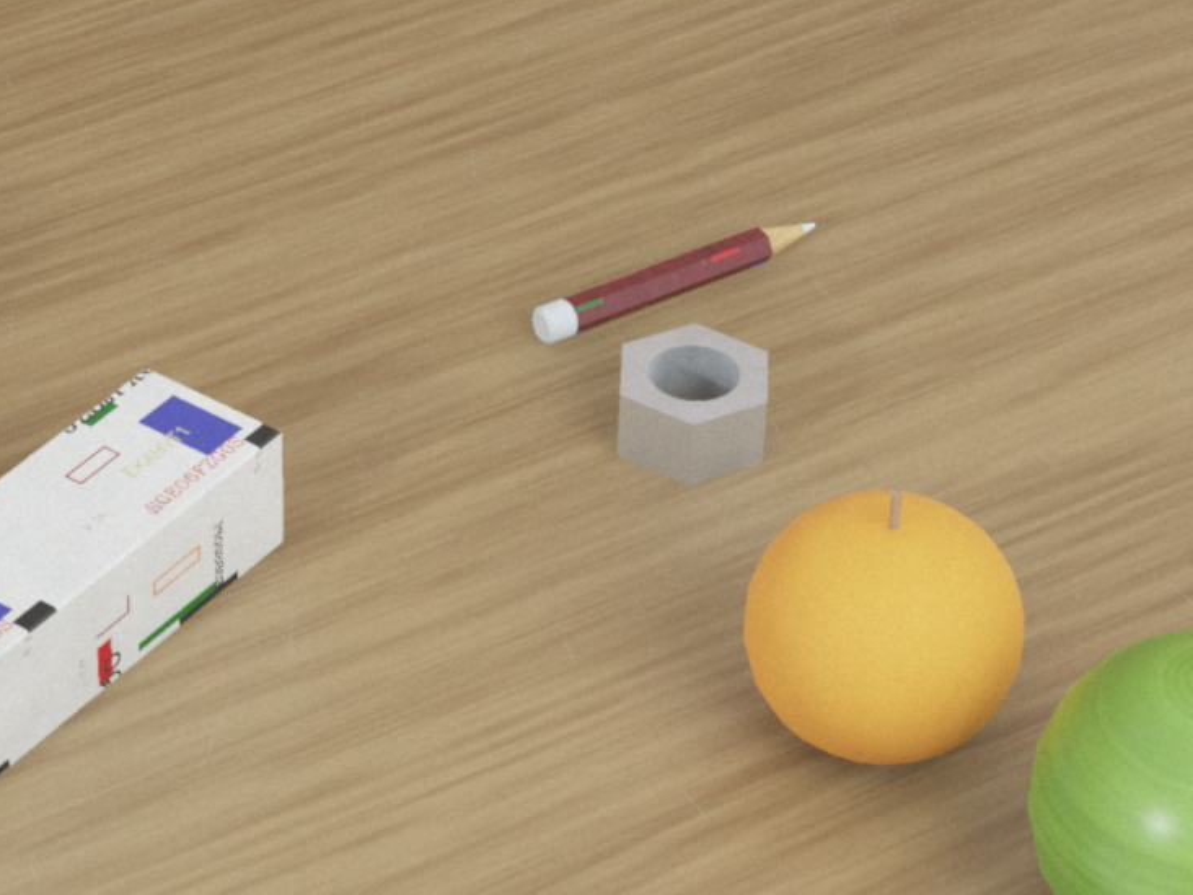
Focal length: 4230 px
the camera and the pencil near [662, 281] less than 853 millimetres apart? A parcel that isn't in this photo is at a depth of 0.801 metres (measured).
No.
